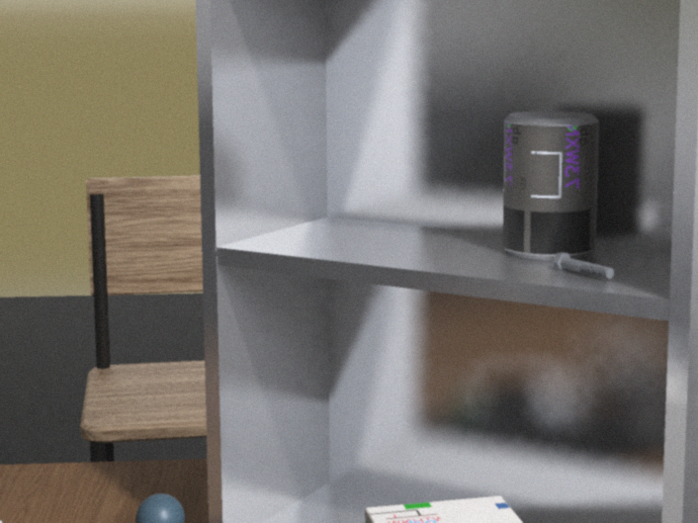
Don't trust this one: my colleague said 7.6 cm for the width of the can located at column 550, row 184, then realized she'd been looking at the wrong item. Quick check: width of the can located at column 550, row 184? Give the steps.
Depth ≈ 107.0 cm
Opposite edges: (503, 184), (596, 186)
Size in the image = √((596 − 503)² + (186 − 184)²) = 93 px
Focal length ≈ 1370 px
True size = depth × size in the image / focal length = 107.0 × 93 / 1370 = 7.3 cm
